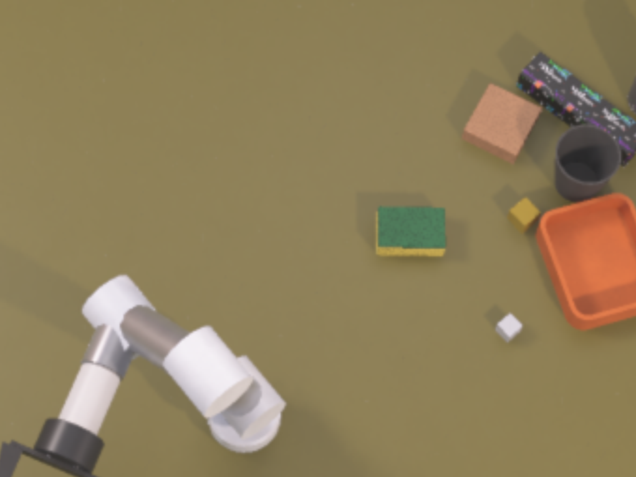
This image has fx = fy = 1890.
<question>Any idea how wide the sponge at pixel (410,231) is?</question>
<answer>0.06 m</answer>
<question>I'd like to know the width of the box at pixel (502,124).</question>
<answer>0.08 m</answer>
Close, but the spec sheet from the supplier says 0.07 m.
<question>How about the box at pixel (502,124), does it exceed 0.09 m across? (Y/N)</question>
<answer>N</answer>
